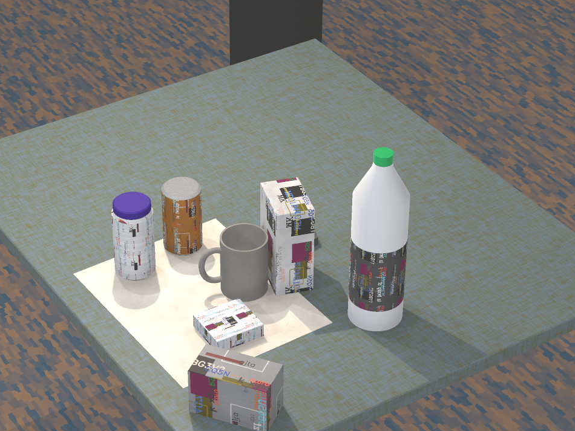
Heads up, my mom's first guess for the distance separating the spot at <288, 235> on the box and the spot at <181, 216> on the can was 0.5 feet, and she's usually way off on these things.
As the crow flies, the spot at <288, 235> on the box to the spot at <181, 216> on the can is 0.7 feet.
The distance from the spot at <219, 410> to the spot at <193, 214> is 1.4 feet.
